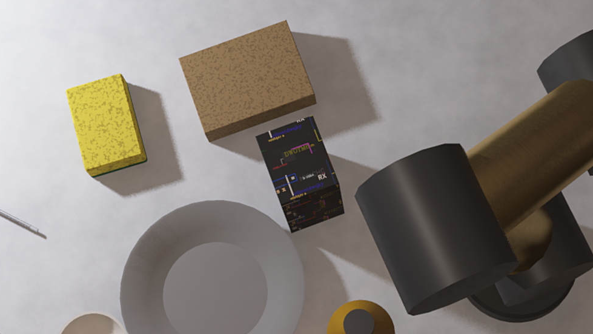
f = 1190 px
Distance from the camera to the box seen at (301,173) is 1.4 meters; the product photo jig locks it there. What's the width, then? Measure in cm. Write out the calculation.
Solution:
Depth = 140.0 cm, as given
Opposite edges: (273, 184), (331, 163)
Apparent size = √((331 − 273)² + (184 − 163)²) = 62 px
Physical size = depth × apparent size / focal length = 140.0 × 62 / 1190 = 7.3 cm
